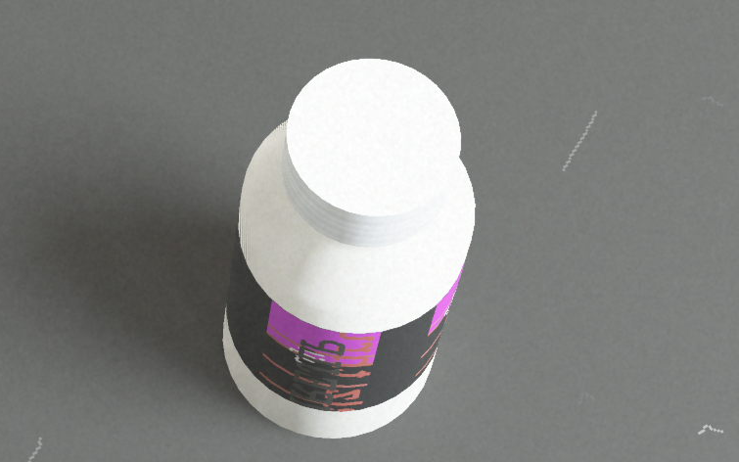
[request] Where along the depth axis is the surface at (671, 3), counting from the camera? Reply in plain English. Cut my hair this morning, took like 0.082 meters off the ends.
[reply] About 0.628 meters from the camera.
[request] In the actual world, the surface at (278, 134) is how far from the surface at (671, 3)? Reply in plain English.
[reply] I get 0.132 meters.
